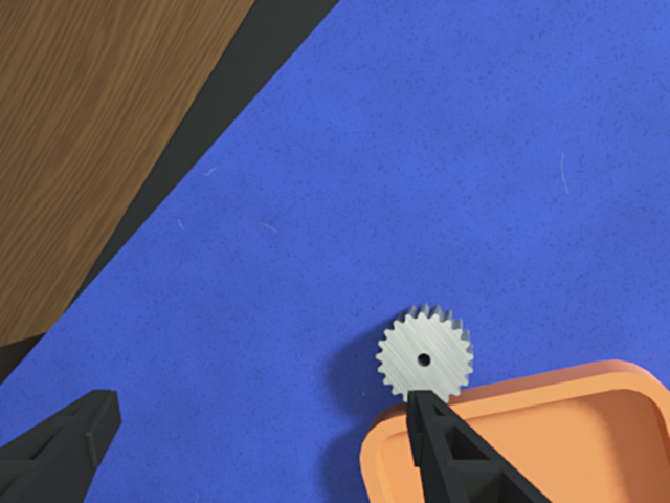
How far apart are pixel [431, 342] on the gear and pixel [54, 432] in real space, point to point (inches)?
6.1
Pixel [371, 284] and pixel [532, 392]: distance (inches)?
3.3
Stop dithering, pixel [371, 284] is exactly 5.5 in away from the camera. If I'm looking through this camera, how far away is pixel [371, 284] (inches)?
5.5
